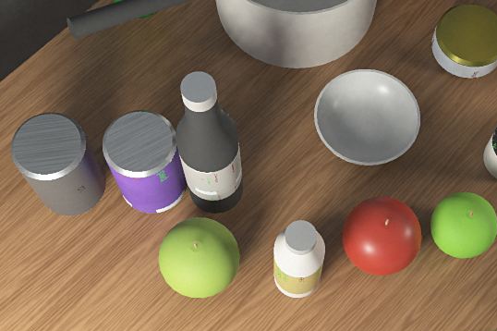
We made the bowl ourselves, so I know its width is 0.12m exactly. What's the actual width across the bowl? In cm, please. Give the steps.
Actual size = 12.0 cm, as given
No estimate is needed, so the answer is 12.0 cm.
